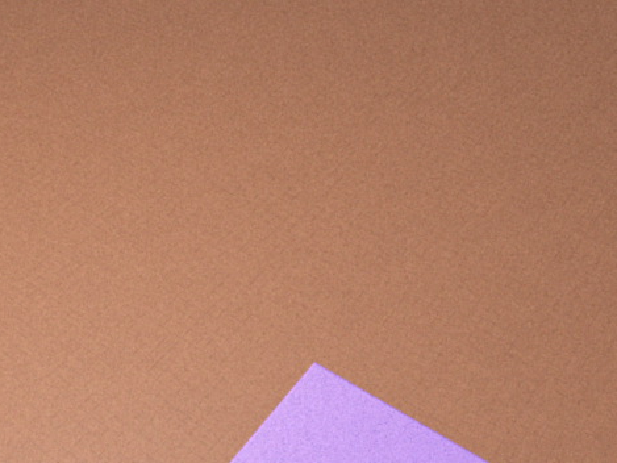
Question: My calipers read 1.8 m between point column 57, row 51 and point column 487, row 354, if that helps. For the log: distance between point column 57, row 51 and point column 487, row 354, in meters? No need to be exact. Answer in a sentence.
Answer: No need to estimate: it's 1.8 m.

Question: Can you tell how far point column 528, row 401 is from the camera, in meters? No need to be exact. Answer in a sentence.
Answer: That's 1.8 m.

